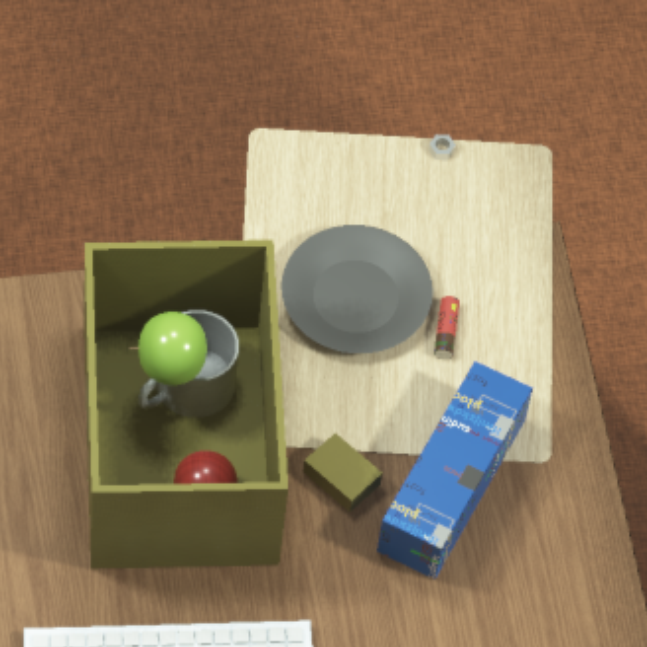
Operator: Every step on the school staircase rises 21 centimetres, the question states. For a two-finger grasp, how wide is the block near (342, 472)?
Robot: 5 centimetres
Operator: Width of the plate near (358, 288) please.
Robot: 16 centimetres
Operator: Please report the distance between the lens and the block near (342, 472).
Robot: 362 centimetres
